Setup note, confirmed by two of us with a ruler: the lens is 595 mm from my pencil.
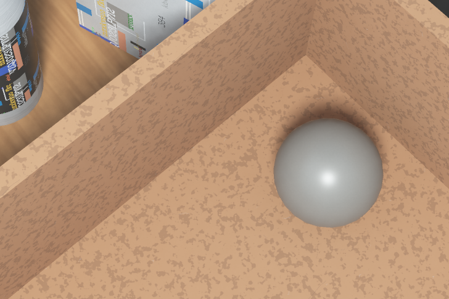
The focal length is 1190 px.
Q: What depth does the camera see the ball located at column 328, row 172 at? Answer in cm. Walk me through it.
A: True span: about 5.6 cm
Endpoints: (289, 133), (367, 211)
Apparent span = sqrt((367 - 289)^2 + (211 - 133)^2) = 110 px
Depth = focal length * true span / apparent span = 1190 * 5.6 / 110 = 60.6 cm
